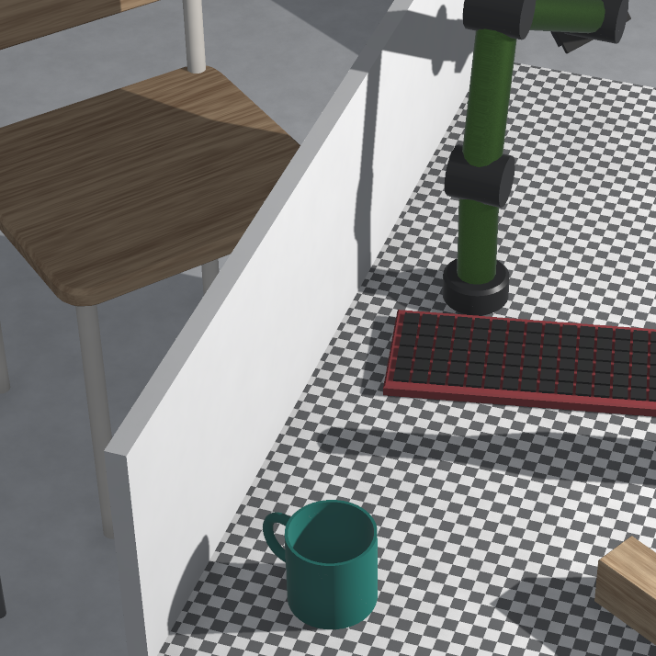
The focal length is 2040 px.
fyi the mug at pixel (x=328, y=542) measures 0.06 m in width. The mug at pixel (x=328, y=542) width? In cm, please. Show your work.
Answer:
Real size = 6.0 cm (from the question)
No estimate is needed, so the answer is 6.0 cm.
